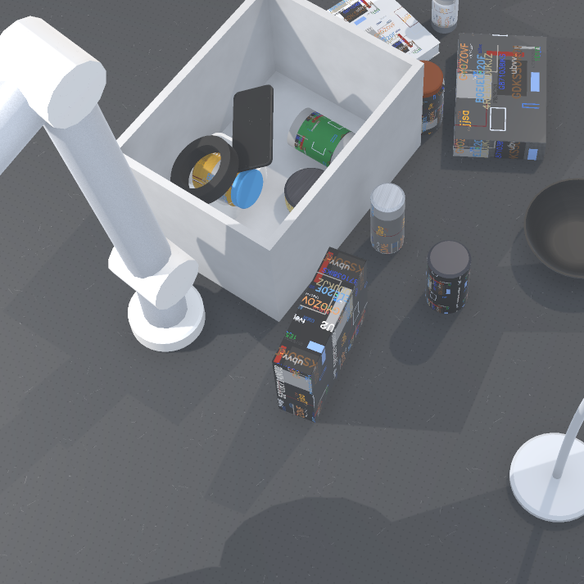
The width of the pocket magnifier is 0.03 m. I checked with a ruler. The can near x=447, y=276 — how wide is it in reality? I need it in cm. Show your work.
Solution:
Depth: about 218.8 cm
Endpoints: (427, 274), (469, 279)
Span in pixels = sqrt((469 - 427)^2 + (279 - 274)^2) = 42 px
Focal length: about 1460 px
Actual span = depth * span in pixels / focal length = 218.8 * 42 / 1460 = 6.3 cm
